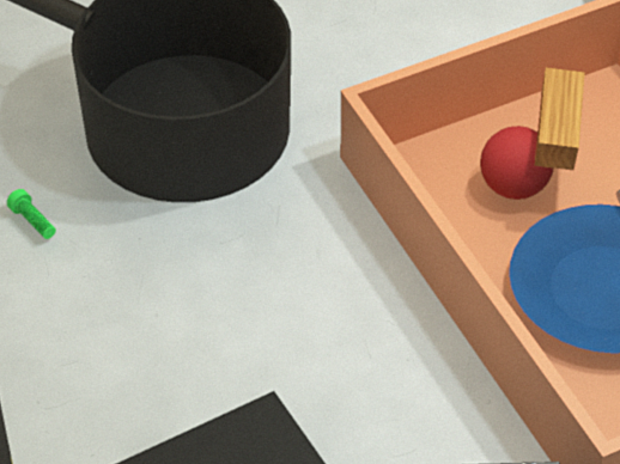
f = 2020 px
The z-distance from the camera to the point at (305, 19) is 171 centimeters.
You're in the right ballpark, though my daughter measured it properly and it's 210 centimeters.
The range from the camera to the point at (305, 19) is 210 centimeters.
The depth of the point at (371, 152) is 188 centimeters.
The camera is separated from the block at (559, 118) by 186 centimeters.
